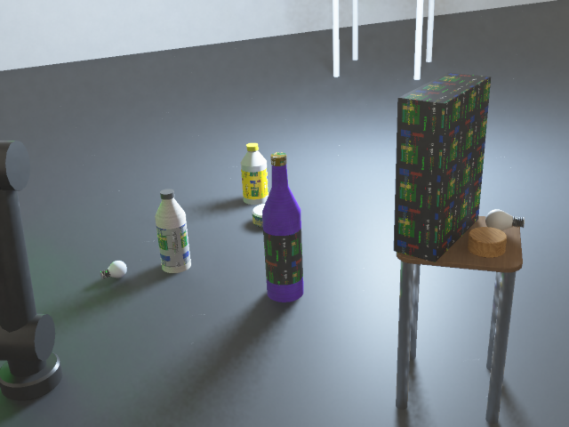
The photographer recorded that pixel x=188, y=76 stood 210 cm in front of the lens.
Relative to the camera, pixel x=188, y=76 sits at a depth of 210 cm.
